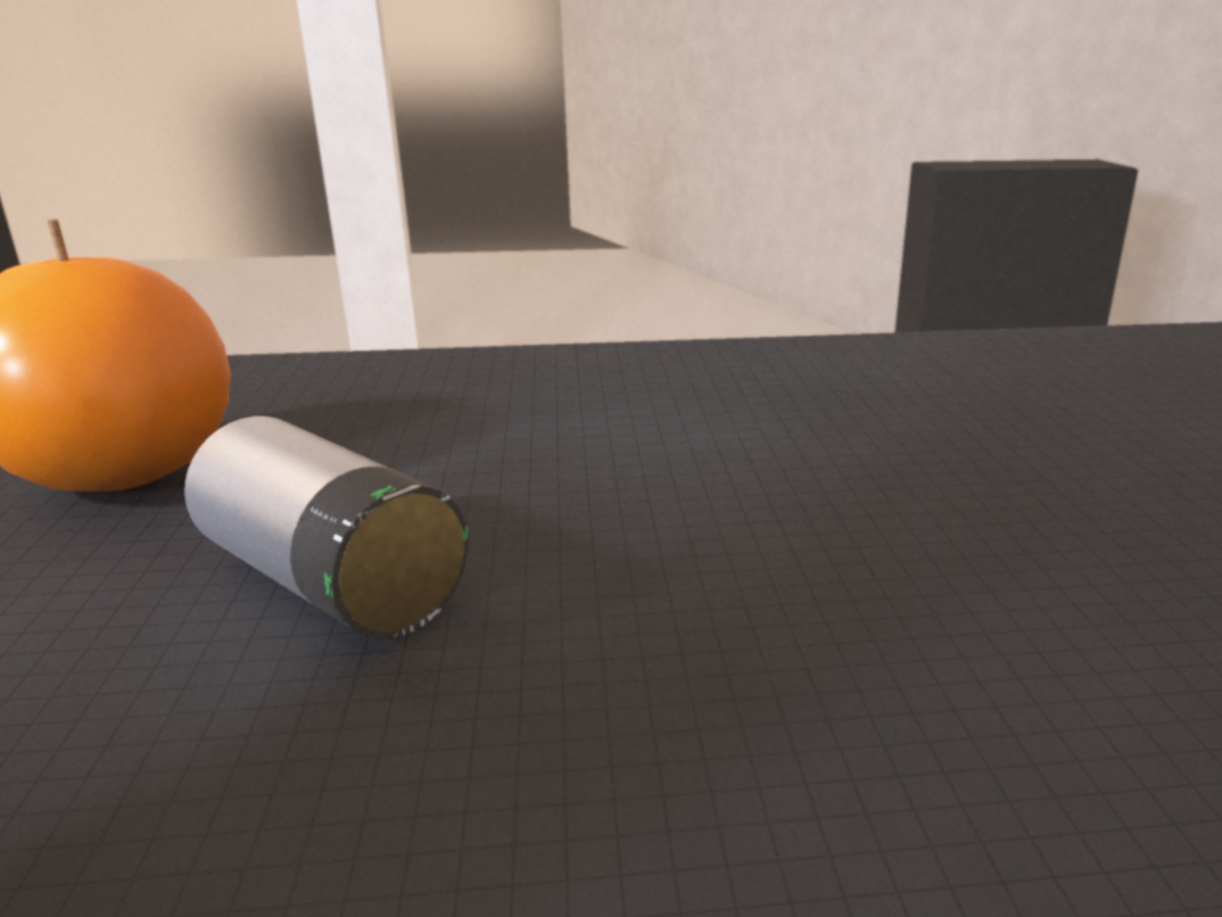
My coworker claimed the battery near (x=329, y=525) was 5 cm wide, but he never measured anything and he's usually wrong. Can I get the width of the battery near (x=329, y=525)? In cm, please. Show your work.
Depth ≈ 20.1 cm
Endpoints: (294, 591), (356, 453)
Apparent span = √((356 − 294)² + (591 − 453)²) = 151 px
Focal length ≈ 970 px
True span = depth × apparent span / focal length = 20.1 × 151 / 970 = 3.1 cm
